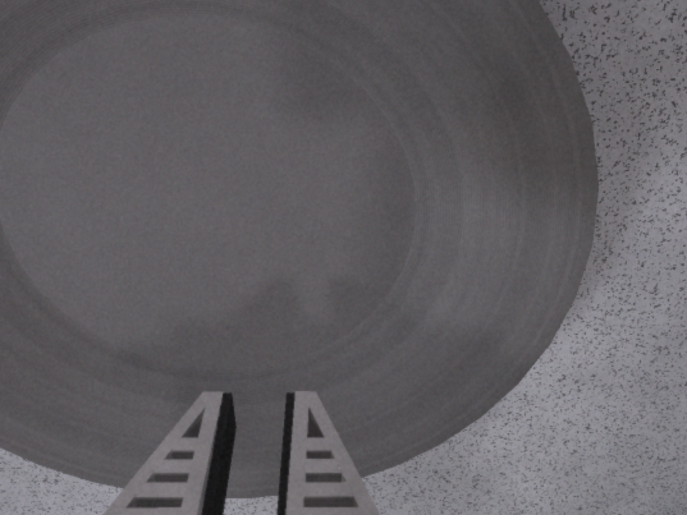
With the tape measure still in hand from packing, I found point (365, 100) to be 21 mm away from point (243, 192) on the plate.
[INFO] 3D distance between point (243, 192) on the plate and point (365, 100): 21 mm
